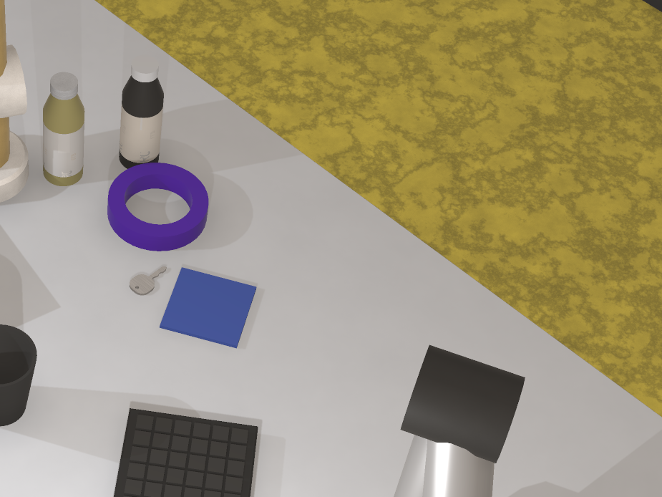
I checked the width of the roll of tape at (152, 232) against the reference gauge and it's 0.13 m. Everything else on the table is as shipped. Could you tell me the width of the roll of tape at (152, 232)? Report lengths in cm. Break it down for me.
True size: about 13.0 cm (given)
Answer: 13.0 cm
